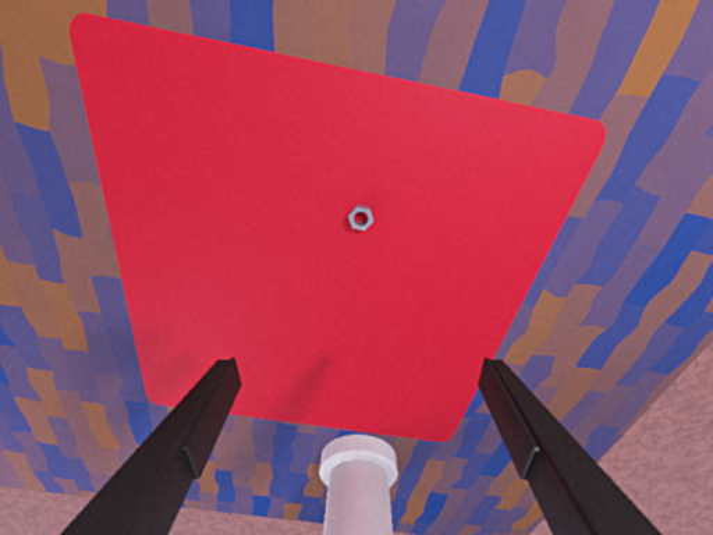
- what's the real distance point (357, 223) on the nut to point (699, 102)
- 22.7cm
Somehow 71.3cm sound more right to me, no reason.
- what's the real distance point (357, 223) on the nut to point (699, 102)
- 22.7cm
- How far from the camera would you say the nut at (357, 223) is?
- 21.5cm
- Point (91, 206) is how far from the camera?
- 21.9cm
